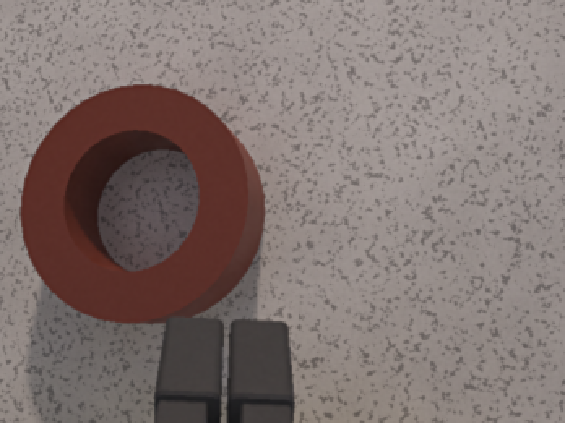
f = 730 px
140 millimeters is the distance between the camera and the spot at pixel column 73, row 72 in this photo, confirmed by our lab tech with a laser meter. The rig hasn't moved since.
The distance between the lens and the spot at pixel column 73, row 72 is 140 millimeters.
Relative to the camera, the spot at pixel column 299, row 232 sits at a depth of 128 millimeters.
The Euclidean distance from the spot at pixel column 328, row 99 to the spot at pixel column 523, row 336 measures 51 millimeters.
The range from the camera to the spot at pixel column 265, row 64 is 134 millimeters.
